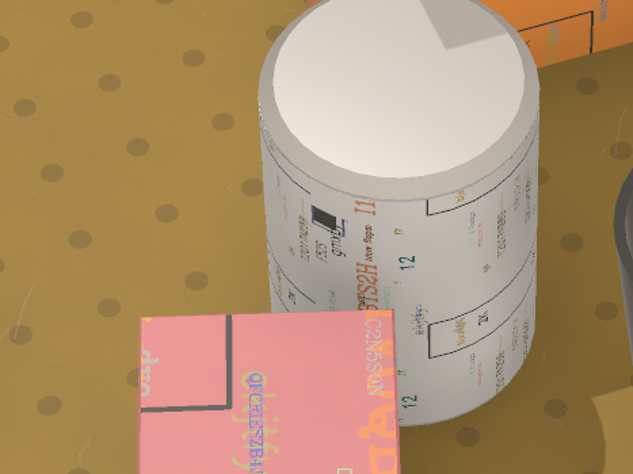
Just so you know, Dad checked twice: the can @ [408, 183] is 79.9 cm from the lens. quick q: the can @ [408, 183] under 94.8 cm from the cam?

Yes

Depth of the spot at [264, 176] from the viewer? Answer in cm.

82.8 cm

